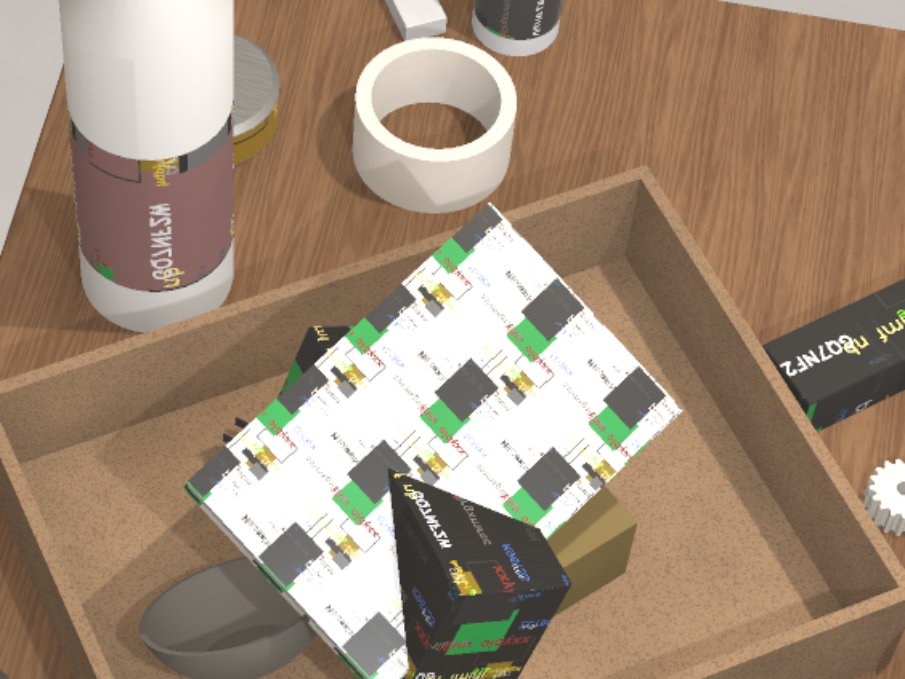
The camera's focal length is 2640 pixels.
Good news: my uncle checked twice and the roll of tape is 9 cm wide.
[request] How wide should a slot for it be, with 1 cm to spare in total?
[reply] 10 cm.
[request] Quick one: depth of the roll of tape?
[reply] 155 cm.
